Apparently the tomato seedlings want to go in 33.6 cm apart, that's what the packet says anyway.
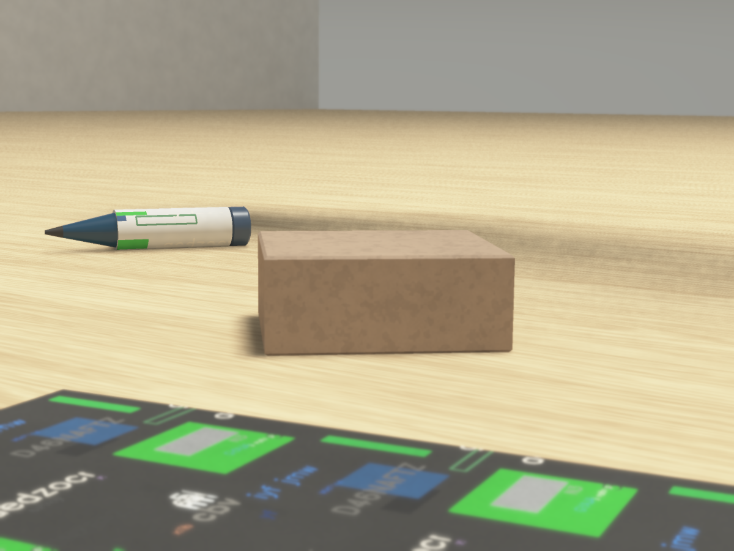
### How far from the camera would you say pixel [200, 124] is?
266 cm.

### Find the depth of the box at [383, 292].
32 cm.

